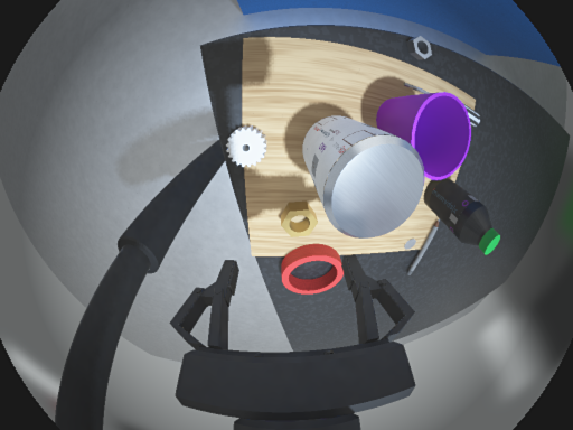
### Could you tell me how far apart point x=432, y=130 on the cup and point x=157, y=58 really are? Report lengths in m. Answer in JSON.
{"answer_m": 1.018}

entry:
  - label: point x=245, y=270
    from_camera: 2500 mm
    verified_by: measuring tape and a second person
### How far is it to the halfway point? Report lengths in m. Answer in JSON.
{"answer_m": 1.25}

